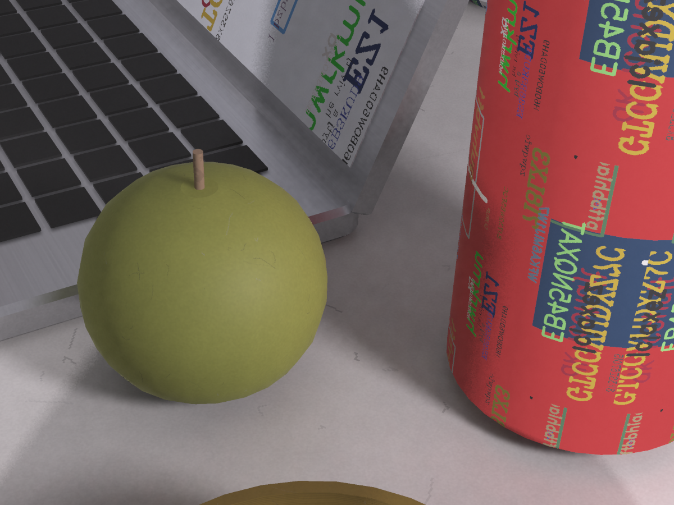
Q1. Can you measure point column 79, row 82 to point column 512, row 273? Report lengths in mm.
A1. 214

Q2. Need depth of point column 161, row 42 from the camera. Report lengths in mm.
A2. 443

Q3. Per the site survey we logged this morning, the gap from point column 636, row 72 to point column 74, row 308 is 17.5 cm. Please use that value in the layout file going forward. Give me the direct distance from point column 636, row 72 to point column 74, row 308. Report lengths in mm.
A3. 175

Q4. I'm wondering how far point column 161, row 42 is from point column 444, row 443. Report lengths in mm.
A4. 223

